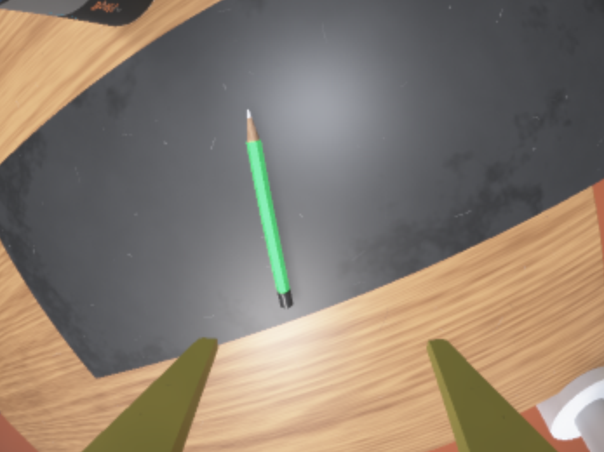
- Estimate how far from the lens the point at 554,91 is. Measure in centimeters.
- about 18.7 cm
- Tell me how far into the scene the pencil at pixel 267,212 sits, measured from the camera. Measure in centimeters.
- about 22.1 cm
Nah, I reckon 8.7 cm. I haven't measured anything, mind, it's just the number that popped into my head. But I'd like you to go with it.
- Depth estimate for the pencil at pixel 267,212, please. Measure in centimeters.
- about 22.1 cm
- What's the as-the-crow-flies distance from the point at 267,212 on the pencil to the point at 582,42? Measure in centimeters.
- about 23 cm
